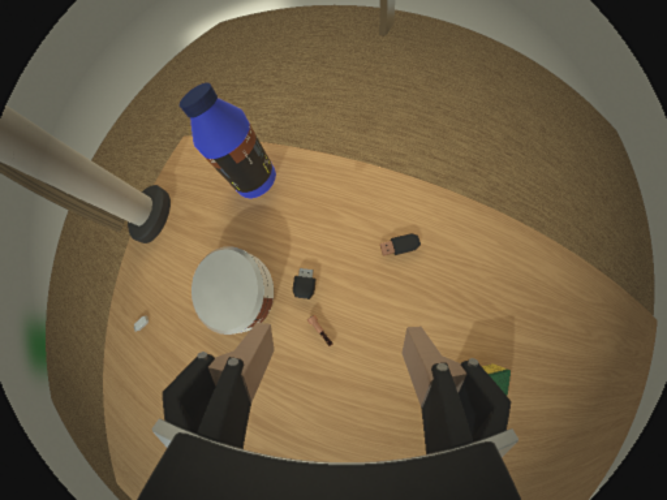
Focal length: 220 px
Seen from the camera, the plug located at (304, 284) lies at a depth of 20.7 centimeters.
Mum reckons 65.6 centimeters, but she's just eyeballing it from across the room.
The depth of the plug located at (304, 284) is 20.7 centimeters.
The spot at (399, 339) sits 19.6 centimeters from the camera.
